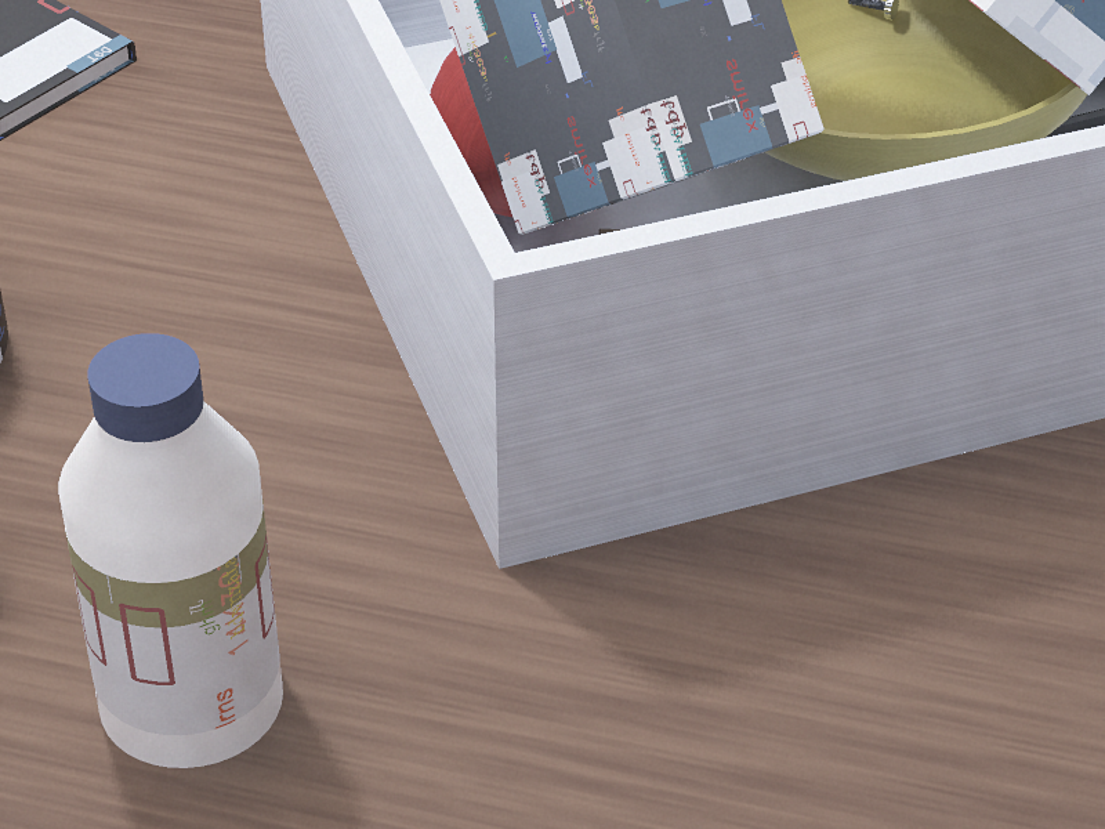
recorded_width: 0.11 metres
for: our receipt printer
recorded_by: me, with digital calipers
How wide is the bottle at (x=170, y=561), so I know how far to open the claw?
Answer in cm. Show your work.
Distance ≈ 70.5 cm
Edge pixels: (71, 562), (266, 538)
Span in the image = √((266 − 71)² + (562 − 538)²) = 196 px
Focal length ≈ 2500 px
Real span = distance × span in the image ÷ focal length = 70.5 × 196 ÷ 2500 = 5.5 cm
